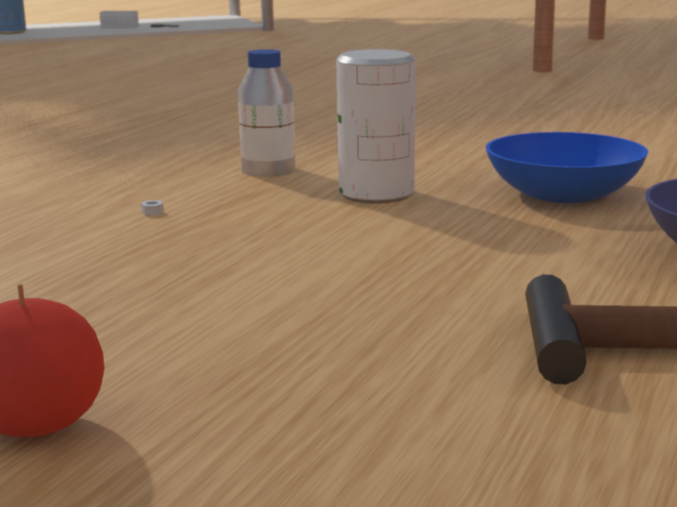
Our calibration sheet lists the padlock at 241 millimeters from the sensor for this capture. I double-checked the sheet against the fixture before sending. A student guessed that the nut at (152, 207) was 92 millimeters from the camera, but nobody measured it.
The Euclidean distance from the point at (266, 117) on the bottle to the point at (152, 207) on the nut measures 162 millimeters.
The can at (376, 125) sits 967 millimeters from the camera.
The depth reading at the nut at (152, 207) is 963 millimeters.
